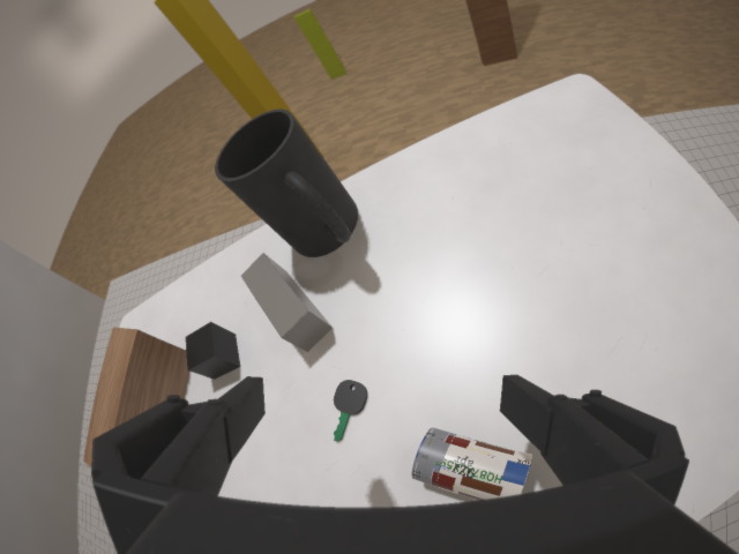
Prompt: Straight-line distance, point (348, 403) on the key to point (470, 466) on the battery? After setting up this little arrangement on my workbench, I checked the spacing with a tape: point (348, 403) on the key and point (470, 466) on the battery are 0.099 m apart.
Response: 0.099 m

